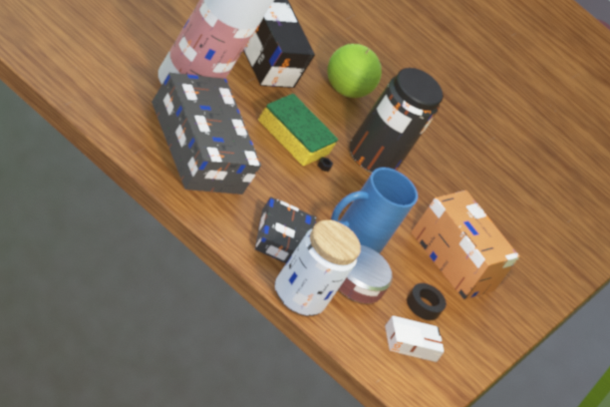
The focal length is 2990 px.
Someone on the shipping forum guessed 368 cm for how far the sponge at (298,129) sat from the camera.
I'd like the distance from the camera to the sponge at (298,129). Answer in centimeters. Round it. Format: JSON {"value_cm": 427}
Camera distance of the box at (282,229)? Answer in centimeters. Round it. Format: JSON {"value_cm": 410}
